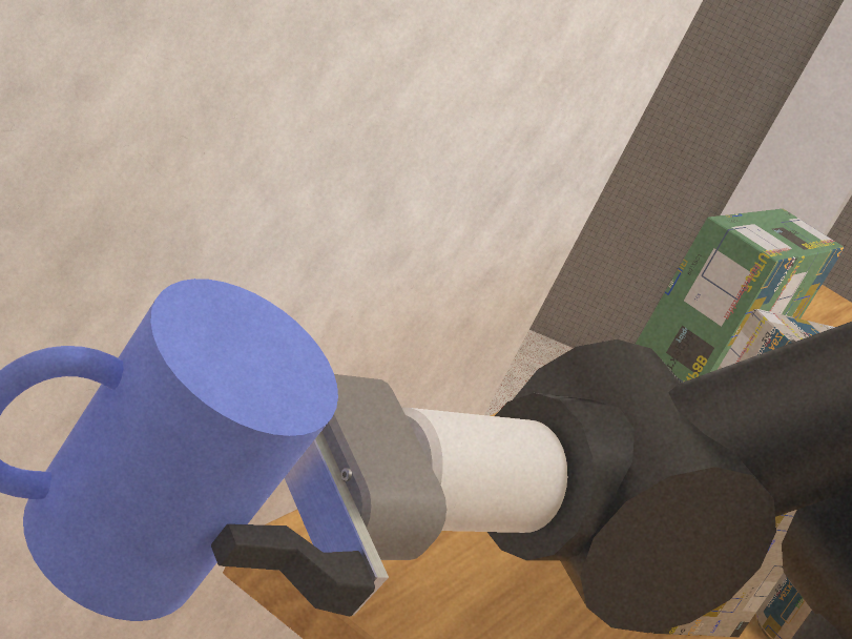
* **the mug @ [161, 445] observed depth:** 17.3in
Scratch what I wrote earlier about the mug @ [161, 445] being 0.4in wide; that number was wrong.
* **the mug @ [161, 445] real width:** 4.7in
